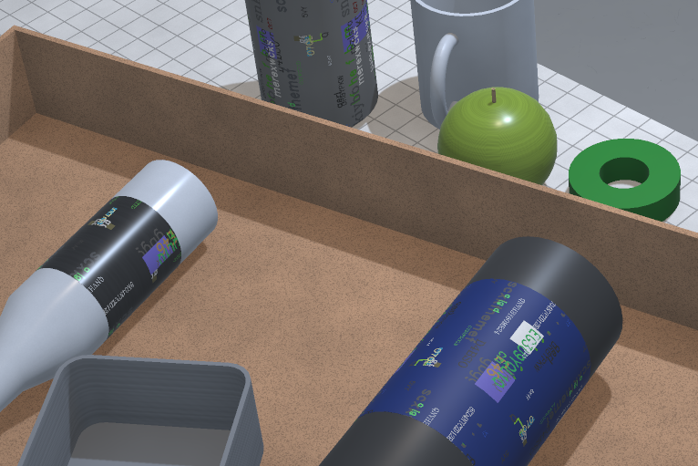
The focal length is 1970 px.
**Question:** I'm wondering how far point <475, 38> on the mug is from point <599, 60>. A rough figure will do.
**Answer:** From point <475, 38> on the mug to point <599, 60> it is 156 centimeters.

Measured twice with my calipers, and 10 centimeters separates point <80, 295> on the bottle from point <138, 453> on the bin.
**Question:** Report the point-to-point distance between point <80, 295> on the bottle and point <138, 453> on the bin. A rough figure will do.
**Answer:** A string stretched from point <80, 295> on the bottle to point <138, 453> on the bin would measure 10 centimeters.

